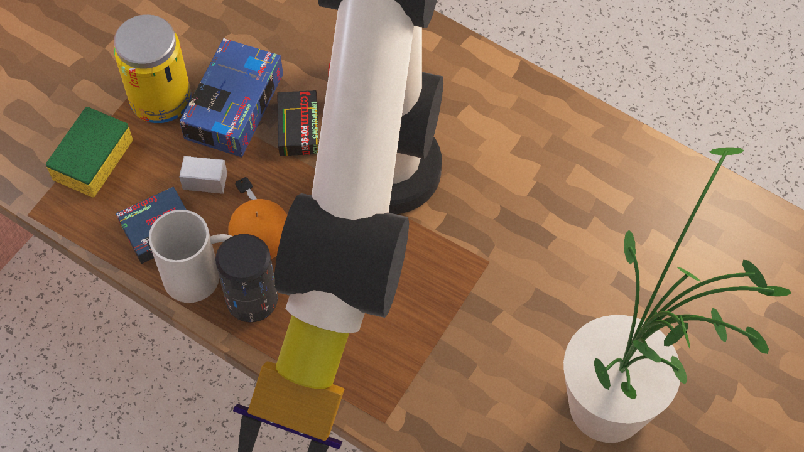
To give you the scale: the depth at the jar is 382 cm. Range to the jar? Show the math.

Depth = 382.0 cm (given)
No estimate is needed, so the answer is 382.0 cm.
